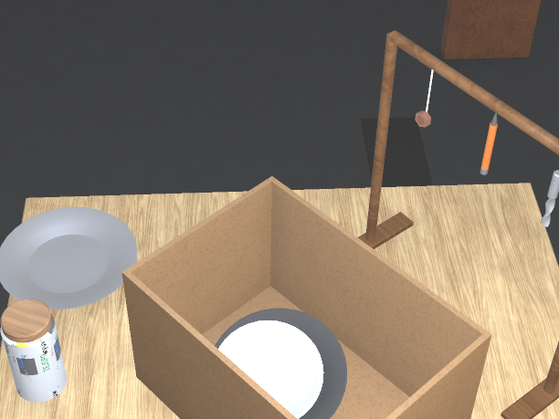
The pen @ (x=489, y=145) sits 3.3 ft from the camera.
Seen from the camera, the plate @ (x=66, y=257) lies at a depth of 4.1 ft.
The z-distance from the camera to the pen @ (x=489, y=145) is 3.3 ft.
